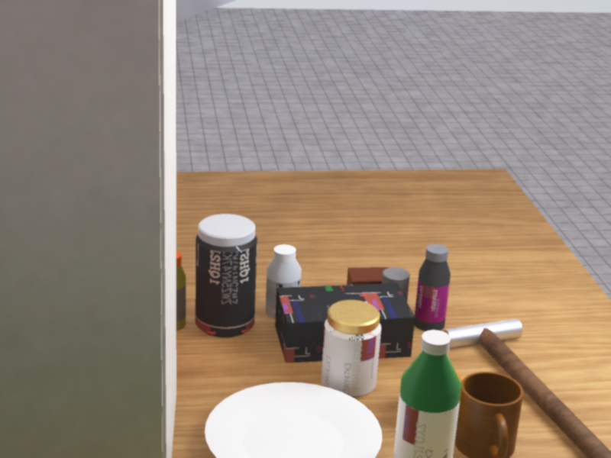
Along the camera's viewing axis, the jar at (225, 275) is 1.47 m out.
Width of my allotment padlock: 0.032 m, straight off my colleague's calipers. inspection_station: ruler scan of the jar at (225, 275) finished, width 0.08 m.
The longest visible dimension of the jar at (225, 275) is 0.17 m.
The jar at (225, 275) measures 0.08 m across.
